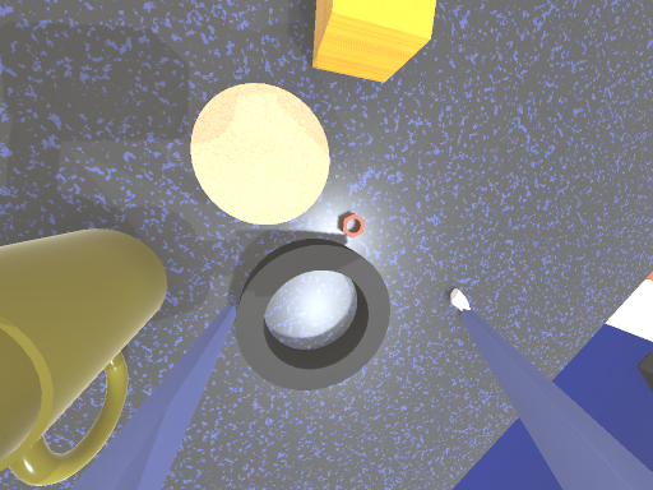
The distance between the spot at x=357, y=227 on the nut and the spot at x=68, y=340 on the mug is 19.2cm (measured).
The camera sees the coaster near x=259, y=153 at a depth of 19.4cm.
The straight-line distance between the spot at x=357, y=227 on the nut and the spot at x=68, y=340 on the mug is 19.2cm.
